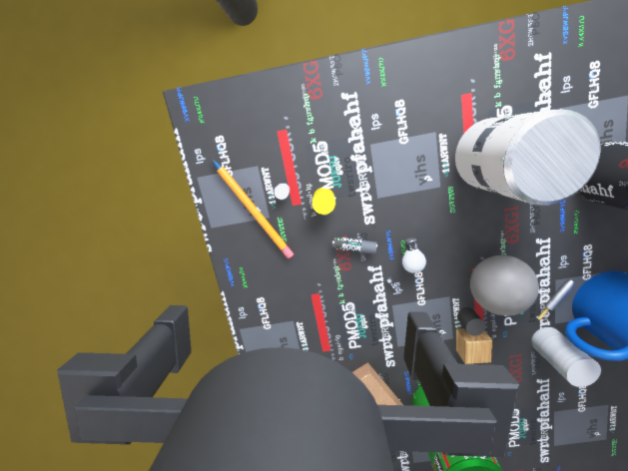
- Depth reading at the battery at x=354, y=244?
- The camera depth at the battery at x=354, y=244 is 0.381 m.
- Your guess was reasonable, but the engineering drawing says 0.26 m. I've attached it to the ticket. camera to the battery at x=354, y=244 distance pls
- The battery at x=354, y=244 has a depth from the camera of 0.26 m.
